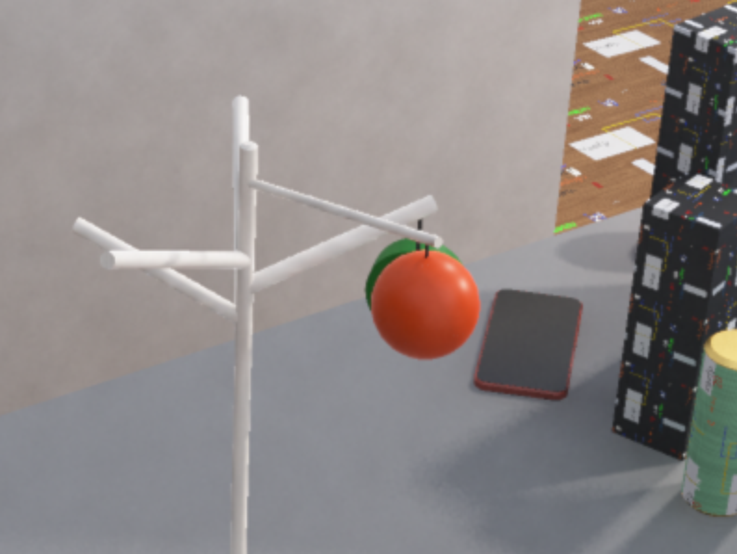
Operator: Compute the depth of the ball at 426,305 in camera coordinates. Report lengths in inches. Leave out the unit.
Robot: 40.5
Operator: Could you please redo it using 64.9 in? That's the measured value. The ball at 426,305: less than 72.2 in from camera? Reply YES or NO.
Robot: YES
